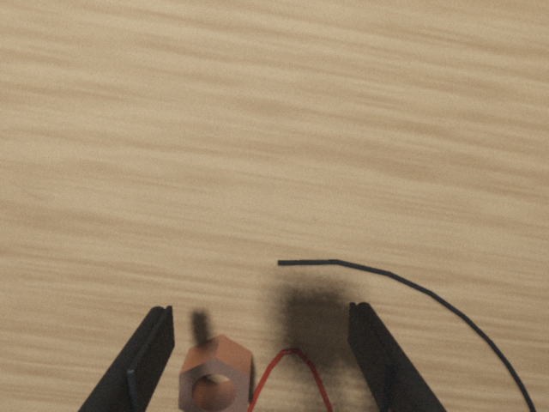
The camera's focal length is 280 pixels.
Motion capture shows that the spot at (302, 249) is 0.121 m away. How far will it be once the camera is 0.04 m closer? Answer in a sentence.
That would be 0.081 m.
